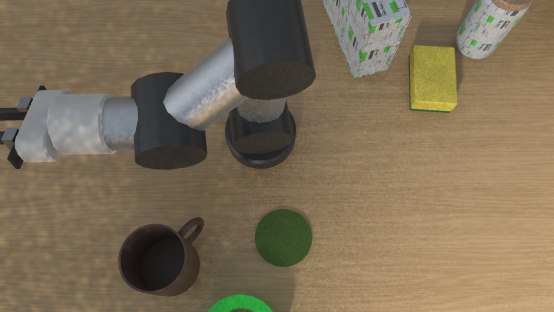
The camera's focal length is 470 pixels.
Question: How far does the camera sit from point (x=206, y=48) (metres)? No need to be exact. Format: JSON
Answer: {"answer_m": 0.83}

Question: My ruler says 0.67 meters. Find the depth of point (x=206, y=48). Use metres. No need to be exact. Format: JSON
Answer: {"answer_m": 0.67}

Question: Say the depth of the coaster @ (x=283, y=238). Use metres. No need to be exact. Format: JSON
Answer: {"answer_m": 0.58}

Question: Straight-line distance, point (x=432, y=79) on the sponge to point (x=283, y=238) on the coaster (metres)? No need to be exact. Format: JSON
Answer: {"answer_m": 0.29}

